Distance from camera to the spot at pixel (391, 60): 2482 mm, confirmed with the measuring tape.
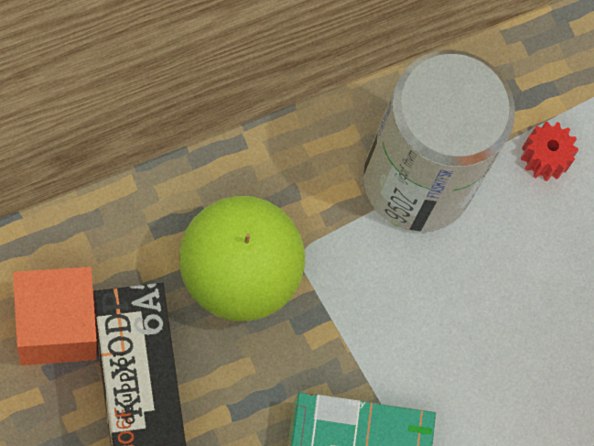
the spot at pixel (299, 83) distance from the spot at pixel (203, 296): 1194 mm.
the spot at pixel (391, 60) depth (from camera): 2482 mm.
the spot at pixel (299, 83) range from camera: 2458 mm.
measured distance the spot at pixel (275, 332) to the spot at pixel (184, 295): 72 mm.
